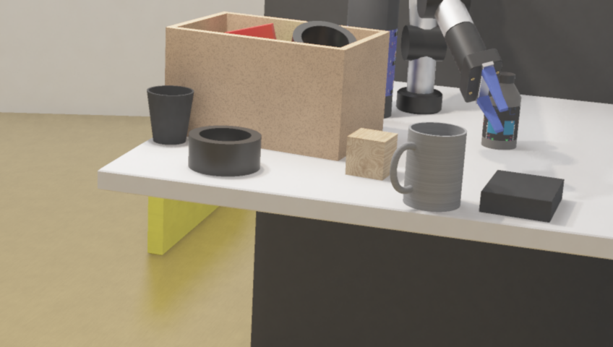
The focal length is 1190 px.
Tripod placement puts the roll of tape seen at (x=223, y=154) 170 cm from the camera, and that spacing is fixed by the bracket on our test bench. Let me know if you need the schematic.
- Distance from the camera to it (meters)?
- 1.7 metres
